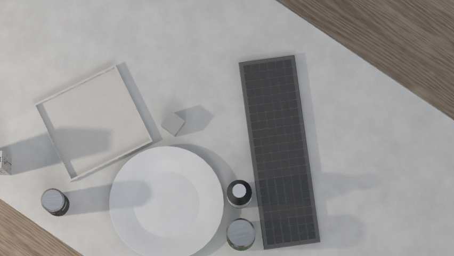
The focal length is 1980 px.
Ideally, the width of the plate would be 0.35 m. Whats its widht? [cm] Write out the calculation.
Distance: about 451.3 cm
Opposite edges: (126, 163), (206, 243)
Span in pixels = sqrt((206 - 126)^2 + (243 - 163)^2) = 113 px
Actual span = distance * span in pixels / focal length = 451.3 * 113 / 1980 = 25.8 cm
